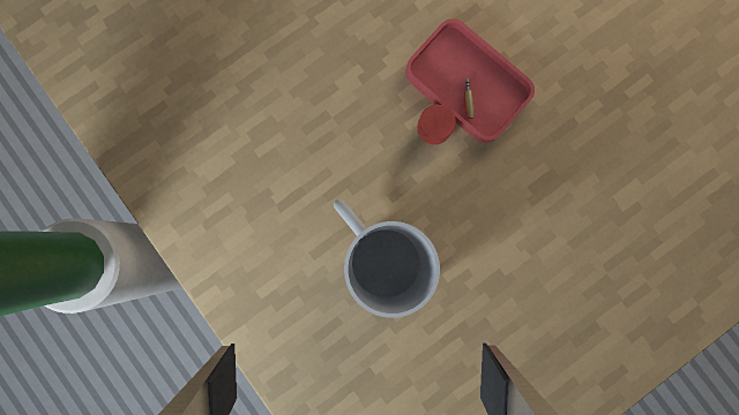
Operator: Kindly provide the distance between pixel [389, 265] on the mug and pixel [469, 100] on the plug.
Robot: Roughly 182 millimetres in a straight line.
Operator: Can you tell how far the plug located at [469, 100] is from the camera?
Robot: Roughly 463 millimetres from the viewpoint.
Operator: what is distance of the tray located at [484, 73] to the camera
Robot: Roughly 474 millimetres.
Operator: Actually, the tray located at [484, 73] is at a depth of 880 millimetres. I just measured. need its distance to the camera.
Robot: 880 millimetres.
